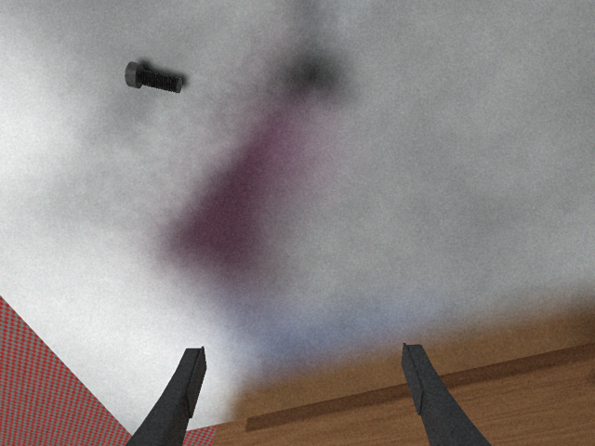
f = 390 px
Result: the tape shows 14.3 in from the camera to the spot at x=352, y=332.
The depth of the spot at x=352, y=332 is 14.3 in.
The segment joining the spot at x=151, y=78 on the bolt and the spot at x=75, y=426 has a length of 71 in.
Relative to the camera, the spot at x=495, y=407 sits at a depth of 20.1 in.
